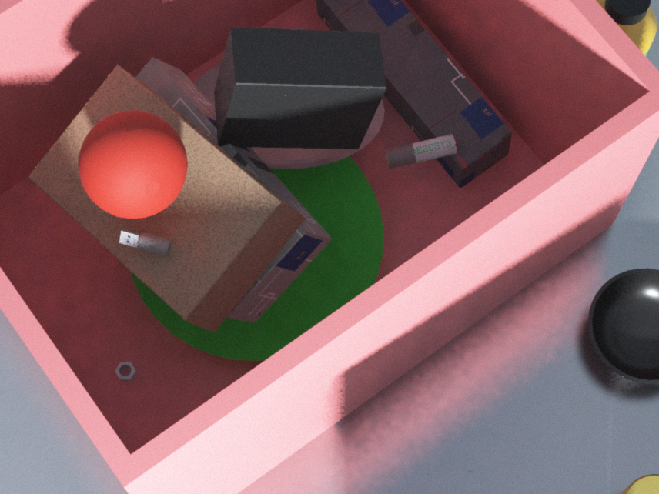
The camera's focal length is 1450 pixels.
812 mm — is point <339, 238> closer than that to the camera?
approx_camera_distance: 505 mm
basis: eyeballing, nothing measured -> no
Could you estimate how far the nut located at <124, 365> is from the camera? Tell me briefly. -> In camera coordinates, the nut located at <124, 365> has a depth of 1033 mm.
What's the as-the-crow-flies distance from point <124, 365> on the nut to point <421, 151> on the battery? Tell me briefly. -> Going straight from point <124, 365> on the nut to point <421, 151> on the battery covers 262 mm.
